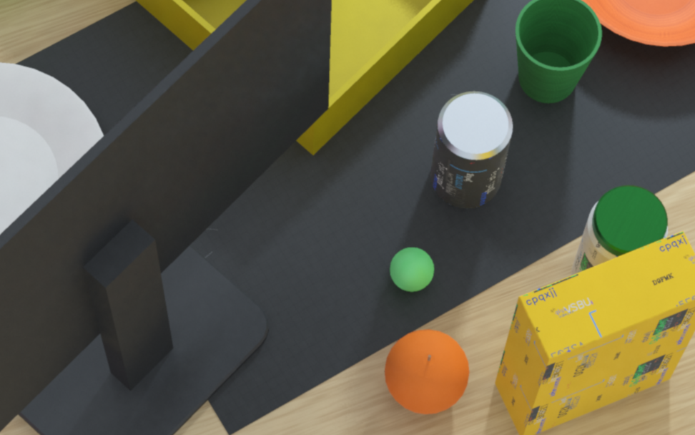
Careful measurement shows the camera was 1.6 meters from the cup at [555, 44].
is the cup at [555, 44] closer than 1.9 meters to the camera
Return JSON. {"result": true}
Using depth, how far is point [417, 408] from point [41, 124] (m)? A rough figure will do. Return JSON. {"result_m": 0.3}
